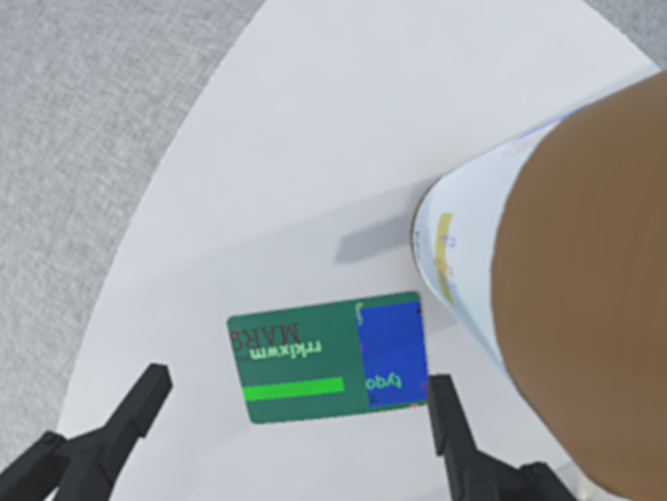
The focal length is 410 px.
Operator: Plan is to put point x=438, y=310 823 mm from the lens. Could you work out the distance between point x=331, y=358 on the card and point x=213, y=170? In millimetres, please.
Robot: Approx. 97 mm
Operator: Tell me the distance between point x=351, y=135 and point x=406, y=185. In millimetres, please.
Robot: Approx. 31 mm
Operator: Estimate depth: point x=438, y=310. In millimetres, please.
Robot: Approx. 172 mm
